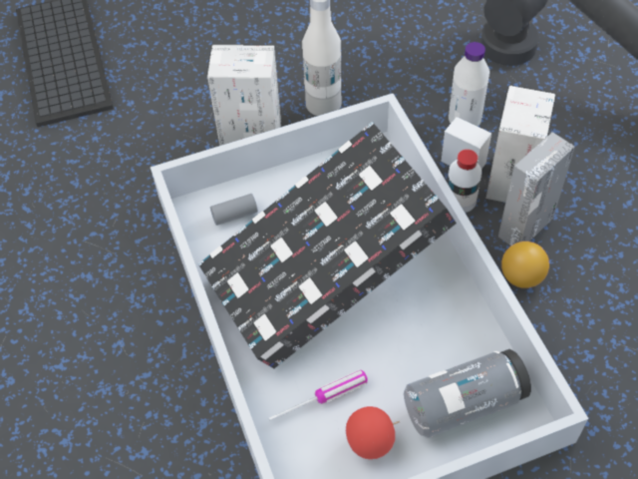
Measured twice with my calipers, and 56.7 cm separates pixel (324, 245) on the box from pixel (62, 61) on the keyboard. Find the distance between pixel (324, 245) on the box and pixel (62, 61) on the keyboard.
56.7 cm
